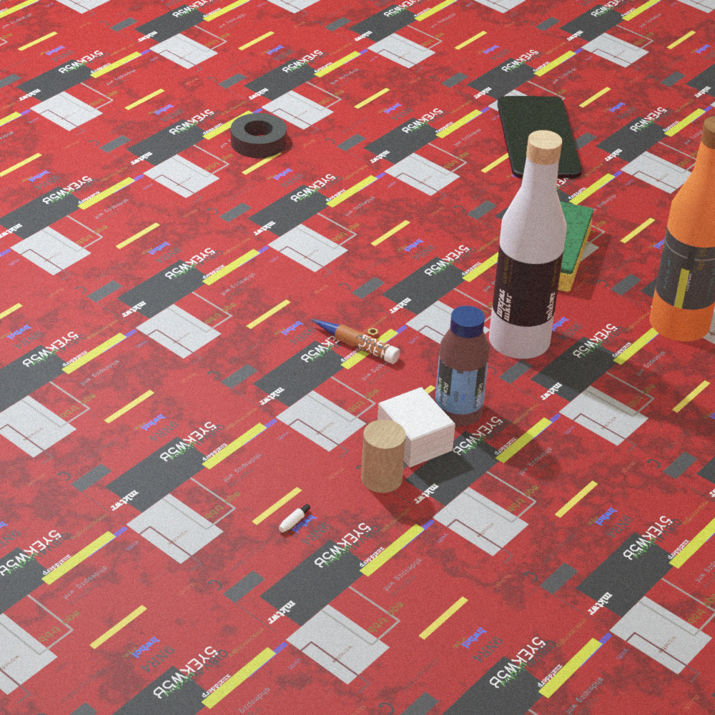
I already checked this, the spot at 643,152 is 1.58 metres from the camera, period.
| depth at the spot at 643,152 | 1.58 metres |
